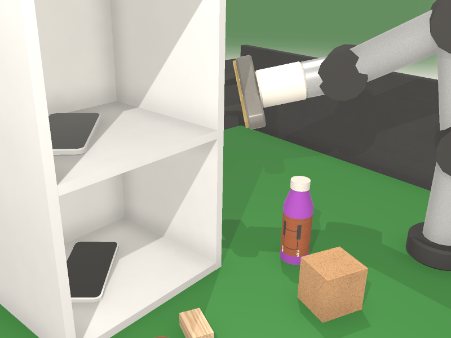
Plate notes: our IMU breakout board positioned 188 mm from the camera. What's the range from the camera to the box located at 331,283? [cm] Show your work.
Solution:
Real size ≈ 8.8 cm
Endpoints: (299, 281), (365, 287)
Size in the image = sqrt((365 - 299)^2 + (287 - 281)^2) = 66 px
Focal length ≈ 490 px
Depth = focal length * real size / size in the image = 490 * 8.8 / 66 = 65.3 cm
